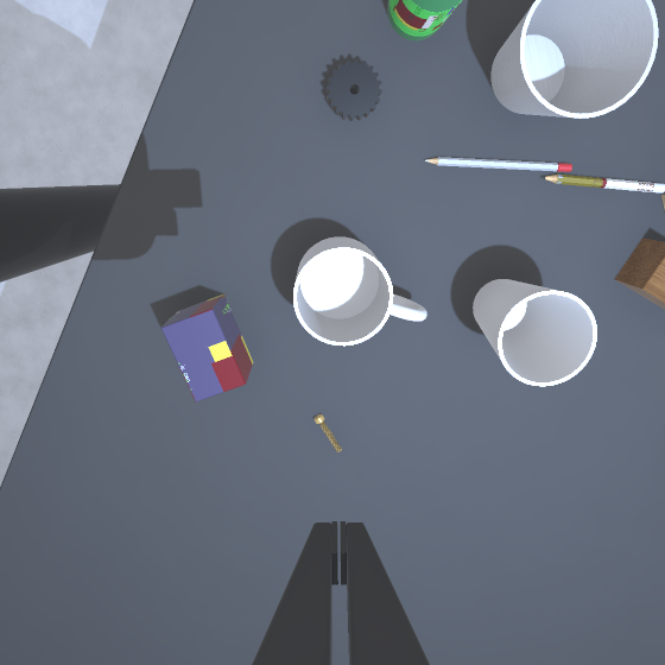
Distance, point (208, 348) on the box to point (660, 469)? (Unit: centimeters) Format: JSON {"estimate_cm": 47}
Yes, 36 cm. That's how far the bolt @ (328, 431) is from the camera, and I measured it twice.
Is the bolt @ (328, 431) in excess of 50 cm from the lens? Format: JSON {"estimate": false}
